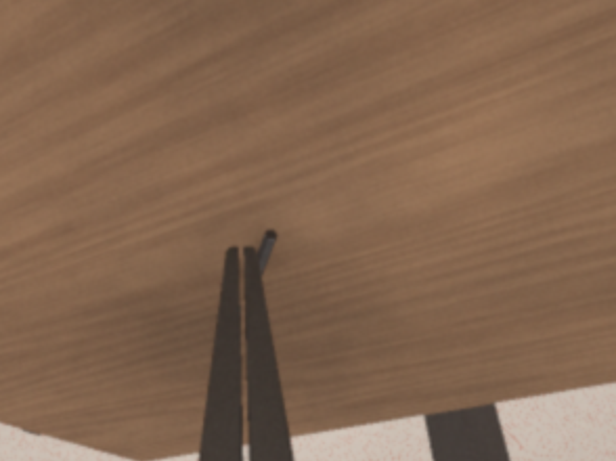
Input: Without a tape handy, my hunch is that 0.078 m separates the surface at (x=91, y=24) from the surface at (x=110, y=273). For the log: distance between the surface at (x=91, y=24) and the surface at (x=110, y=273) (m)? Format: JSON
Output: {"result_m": 0.1}
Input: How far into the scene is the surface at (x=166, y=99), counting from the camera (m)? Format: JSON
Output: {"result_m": 0.123}
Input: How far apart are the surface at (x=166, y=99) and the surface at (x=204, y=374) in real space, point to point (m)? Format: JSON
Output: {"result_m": 0.175}
